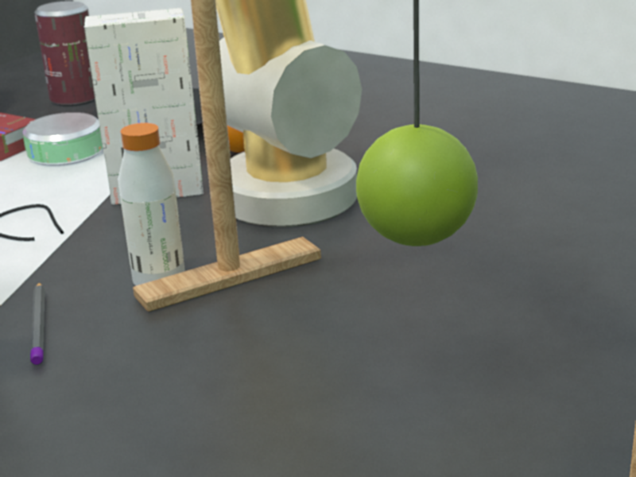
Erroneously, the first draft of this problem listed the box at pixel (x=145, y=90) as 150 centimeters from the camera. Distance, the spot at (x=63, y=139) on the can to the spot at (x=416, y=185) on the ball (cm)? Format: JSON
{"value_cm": 66}
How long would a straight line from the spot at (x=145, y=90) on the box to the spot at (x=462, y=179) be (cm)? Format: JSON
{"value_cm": 50.4}
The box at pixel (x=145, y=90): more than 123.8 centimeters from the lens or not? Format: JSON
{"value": false}
